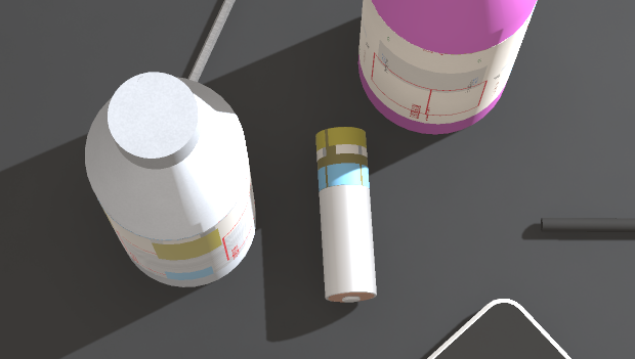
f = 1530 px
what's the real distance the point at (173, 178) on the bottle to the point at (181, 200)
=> About 1.2 centimeters.
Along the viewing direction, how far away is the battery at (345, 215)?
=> The battery at (345, 215) sits about 62.2 centimeters away.
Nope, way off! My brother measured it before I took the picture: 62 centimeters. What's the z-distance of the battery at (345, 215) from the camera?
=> 62 centimeters from the camera.
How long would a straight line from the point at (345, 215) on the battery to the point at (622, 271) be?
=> I get 11.8 centimeters.
